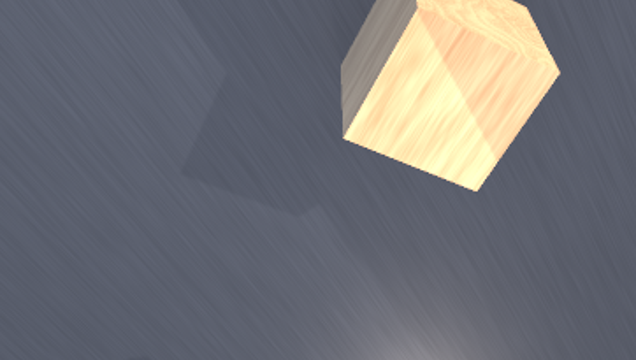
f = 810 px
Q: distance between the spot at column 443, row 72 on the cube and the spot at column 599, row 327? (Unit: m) Close to 0.154 m.
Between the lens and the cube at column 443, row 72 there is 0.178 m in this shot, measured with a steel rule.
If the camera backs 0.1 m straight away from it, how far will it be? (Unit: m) That comes to 0.278 m.
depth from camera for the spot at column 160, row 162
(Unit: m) Depth: 0.237 m.
